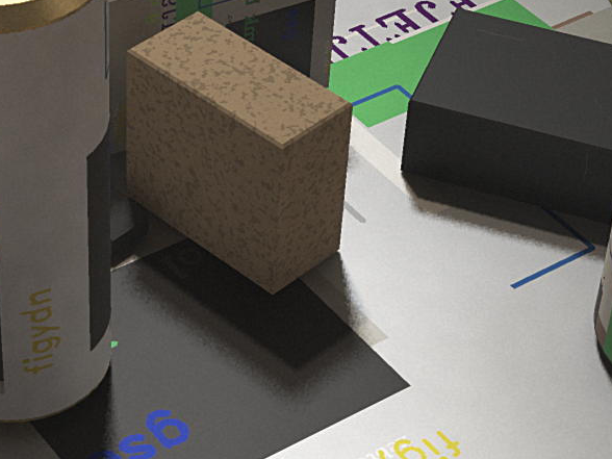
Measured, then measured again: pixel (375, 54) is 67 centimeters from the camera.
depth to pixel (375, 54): 67 centimeters
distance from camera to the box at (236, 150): 55.8 centimeters
